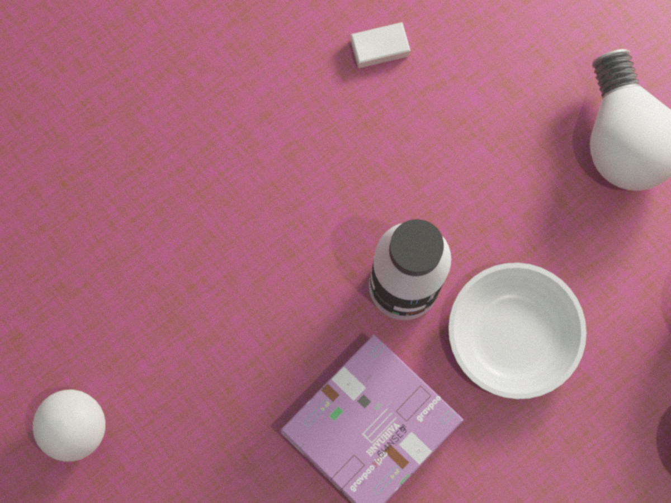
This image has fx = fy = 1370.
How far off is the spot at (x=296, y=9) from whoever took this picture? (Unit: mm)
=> 909mm
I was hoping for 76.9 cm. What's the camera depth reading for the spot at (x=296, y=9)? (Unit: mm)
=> 909mm
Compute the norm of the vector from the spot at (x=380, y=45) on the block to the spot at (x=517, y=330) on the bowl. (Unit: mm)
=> 205mm
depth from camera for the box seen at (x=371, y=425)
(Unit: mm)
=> 824mm
